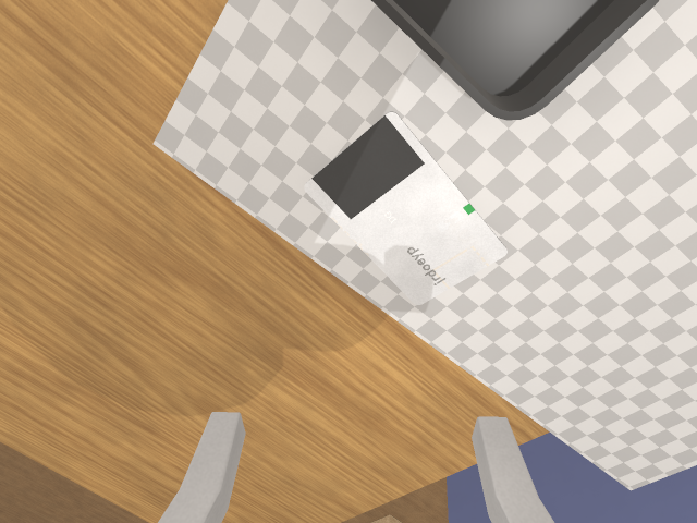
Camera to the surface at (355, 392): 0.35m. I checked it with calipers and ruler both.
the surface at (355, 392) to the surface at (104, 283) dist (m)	0.21
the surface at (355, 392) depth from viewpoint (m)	0.35
